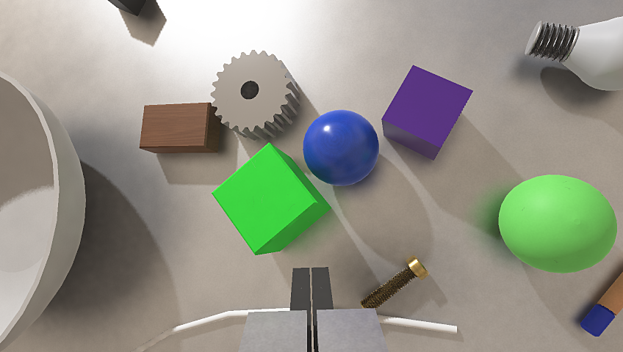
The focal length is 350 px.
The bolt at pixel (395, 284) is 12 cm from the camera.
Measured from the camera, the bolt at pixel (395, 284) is 12 cm away.
